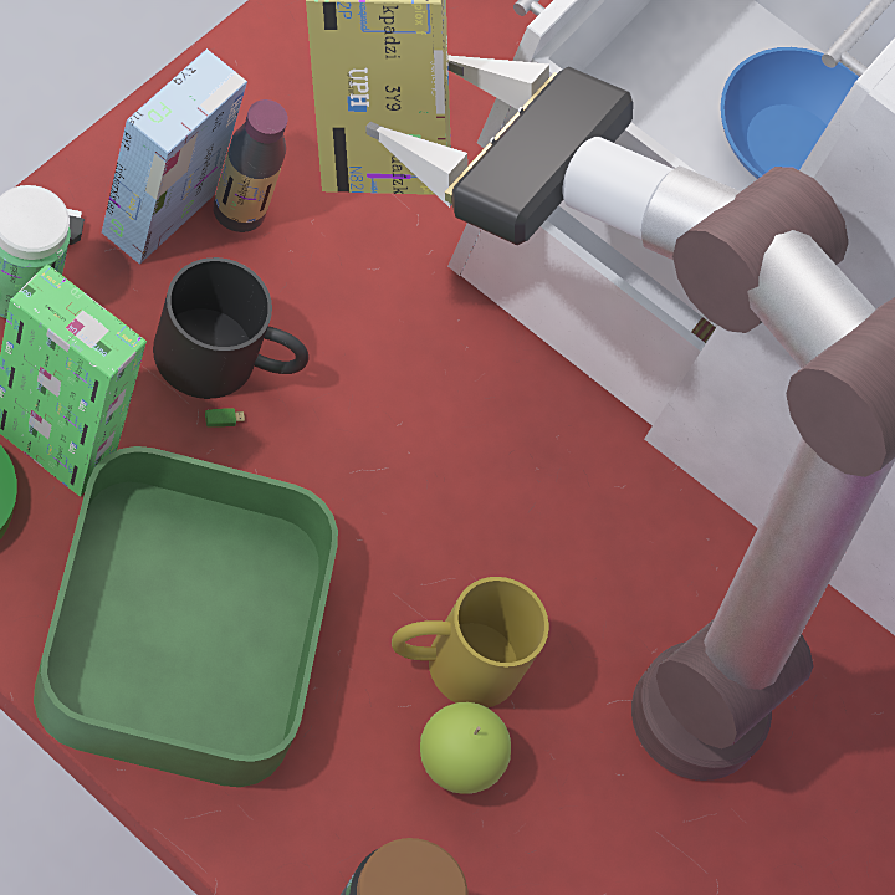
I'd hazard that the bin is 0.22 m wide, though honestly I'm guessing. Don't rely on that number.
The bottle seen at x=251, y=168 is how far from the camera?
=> 2.04 m
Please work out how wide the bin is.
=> 0.19 m
